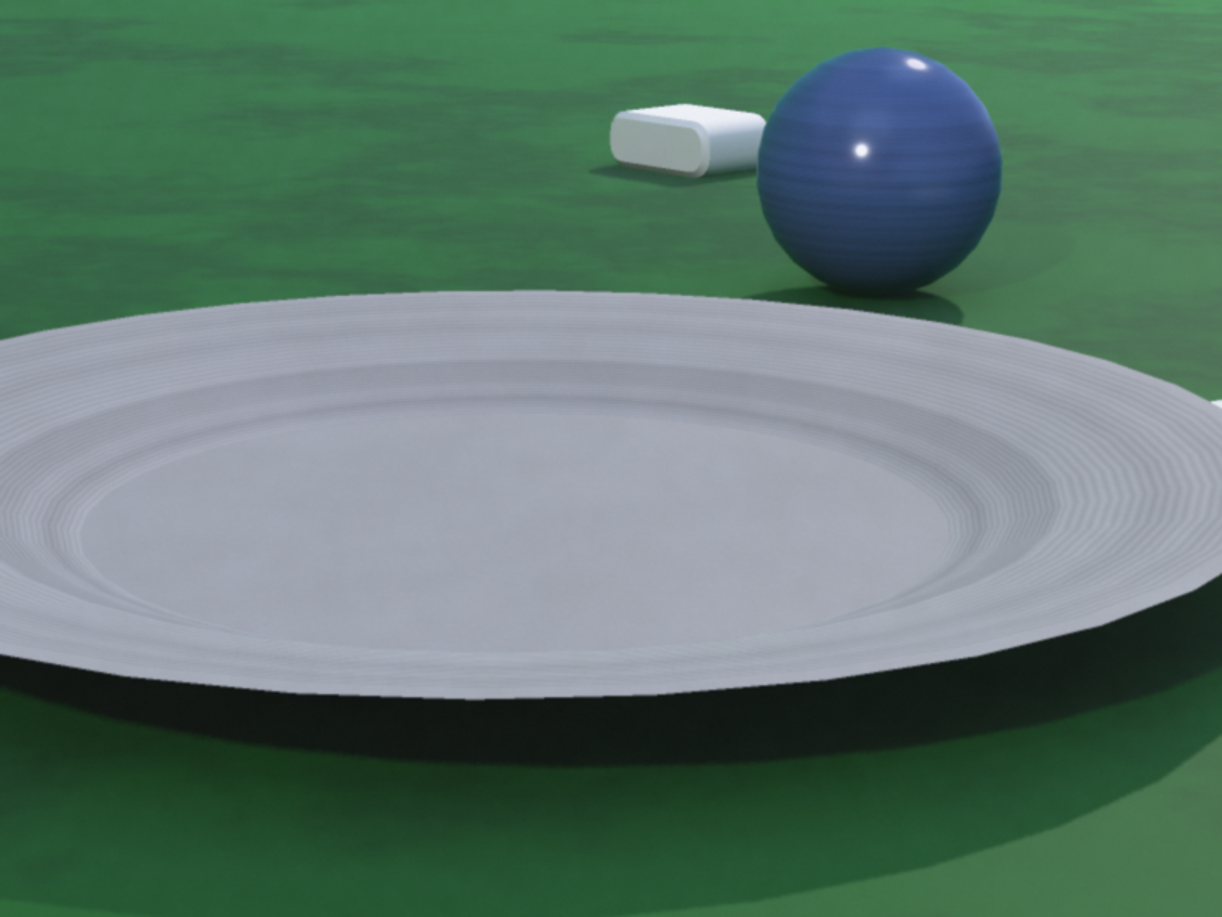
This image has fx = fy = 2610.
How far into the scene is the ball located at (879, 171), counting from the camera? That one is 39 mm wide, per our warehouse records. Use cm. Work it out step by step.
Physical size ≈ 3.9 cm (given)
Edge pixels: (757, 171), (1001, 171)
Size in pixels = 1001 - 757 = 244 px
Depth = focal length * physical size / size in pixels = 2610 * 3.9 / 244 = 41.7 cm
